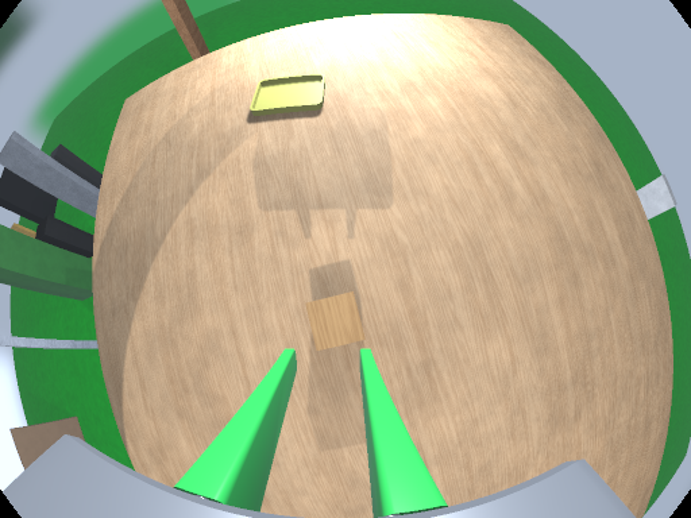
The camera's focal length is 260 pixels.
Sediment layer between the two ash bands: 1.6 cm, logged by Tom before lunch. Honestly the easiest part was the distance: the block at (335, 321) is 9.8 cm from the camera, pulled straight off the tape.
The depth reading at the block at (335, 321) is 9.8 cm.
